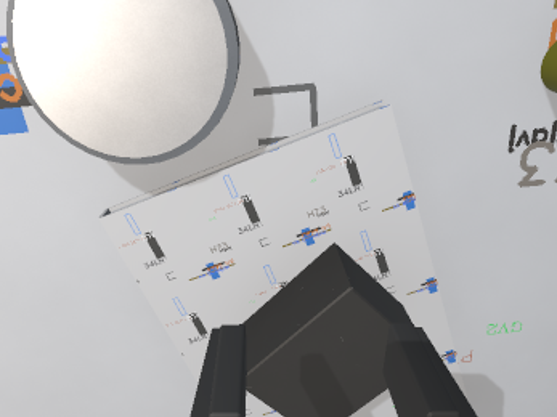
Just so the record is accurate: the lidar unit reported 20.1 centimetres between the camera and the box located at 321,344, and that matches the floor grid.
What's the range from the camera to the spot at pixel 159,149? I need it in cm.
18.8 centimetres.
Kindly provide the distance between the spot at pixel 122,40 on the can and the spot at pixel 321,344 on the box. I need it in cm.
14.8 centimetres.
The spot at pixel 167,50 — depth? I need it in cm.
17.4 centimetres.
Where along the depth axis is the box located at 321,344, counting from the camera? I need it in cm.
20.1 centimetres.
